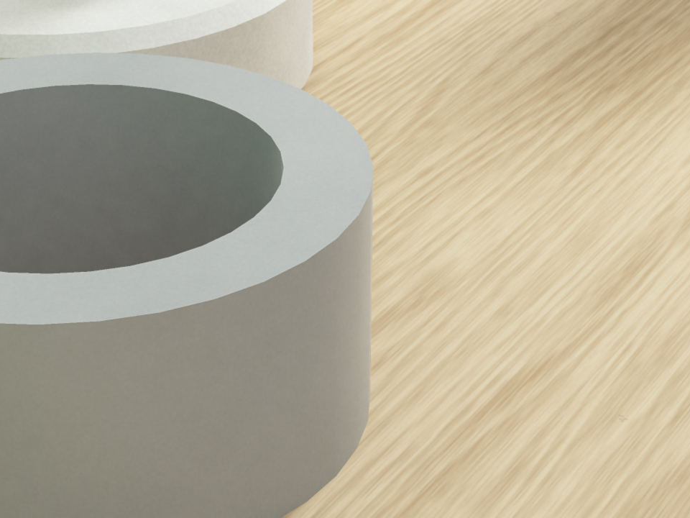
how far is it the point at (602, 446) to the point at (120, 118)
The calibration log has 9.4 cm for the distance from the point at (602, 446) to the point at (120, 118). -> 9.4 cm.
